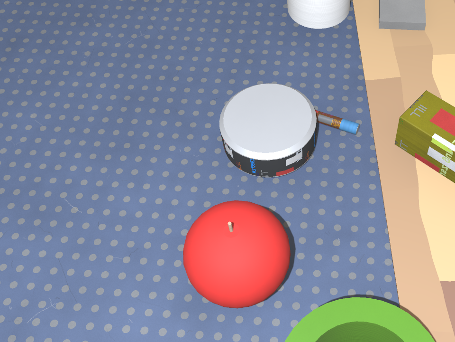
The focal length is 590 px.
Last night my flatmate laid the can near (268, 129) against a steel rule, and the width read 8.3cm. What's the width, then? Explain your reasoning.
Real size: about 8.3 cm (given)
There's nothing to calculate: the width is 8.3 cm.
